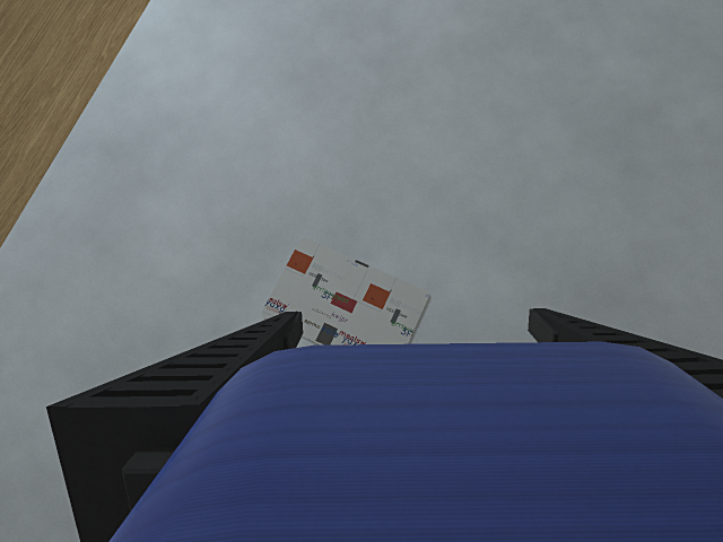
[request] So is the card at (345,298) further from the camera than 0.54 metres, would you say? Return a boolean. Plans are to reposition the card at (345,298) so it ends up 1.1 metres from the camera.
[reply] false
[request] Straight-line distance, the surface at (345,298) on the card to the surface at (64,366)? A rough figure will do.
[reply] 0.17 metres
